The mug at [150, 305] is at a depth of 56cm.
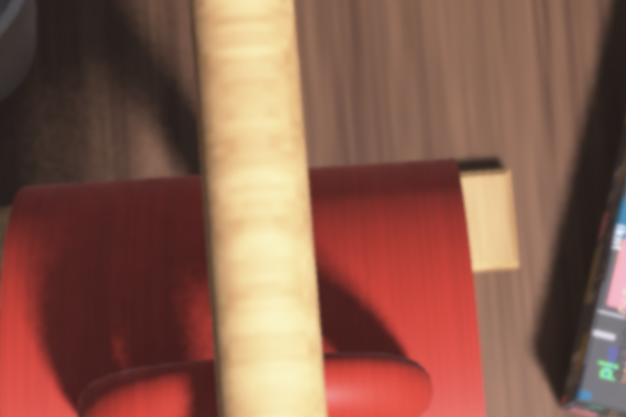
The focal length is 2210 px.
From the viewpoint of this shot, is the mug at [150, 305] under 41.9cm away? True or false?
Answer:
false
